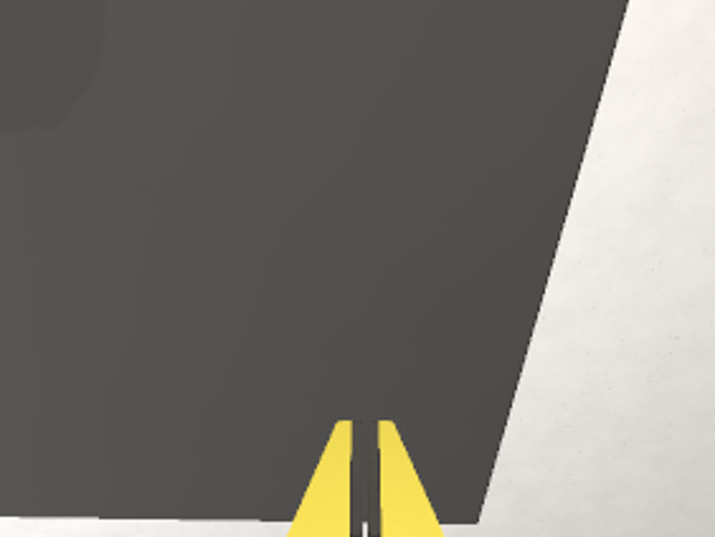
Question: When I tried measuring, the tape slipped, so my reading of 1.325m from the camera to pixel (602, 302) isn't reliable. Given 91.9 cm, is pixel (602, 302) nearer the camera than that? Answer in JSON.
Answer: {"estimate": false}

